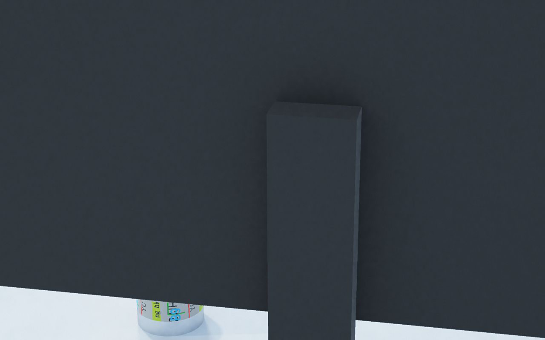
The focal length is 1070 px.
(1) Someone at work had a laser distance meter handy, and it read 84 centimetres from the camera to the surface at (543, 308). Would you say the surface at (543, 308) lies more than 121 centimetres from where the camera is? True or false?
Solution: false
